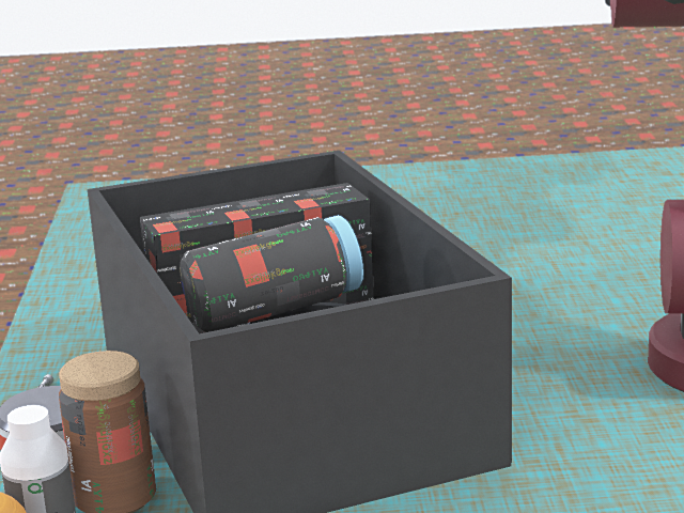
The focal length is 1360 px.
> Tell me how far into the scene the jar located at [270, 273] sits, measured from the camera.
About 111cm.
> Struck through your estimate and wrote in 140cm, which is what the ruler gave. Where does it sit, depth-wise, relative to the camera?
You said it's 140cm.
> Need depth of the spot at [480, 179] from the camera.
Depth: 229cm.
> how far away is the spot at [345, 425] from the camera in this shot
The camera is 133cm from the spot at [345, 425].
